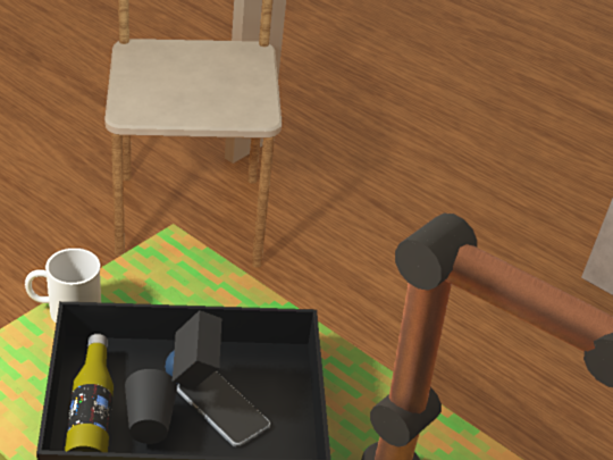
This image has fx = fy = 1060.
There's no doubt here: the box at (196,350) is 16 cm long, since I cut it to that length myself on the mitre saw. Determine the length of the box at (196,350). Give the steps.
Real span: about 16.0 cm (from the question)
So the length is 16.0 cm.
